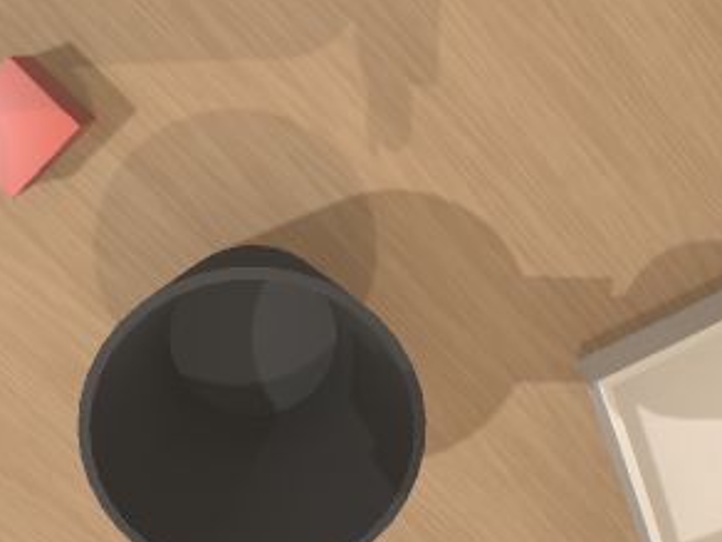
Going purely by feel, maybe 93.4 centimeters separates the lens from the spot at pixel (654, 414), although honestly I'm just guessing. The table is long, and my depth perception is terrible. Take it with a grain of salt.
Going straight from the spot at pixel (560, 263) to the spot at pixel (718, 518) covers 12.6 centimeters.
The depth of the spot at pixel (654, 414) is 32.8 centimeters.
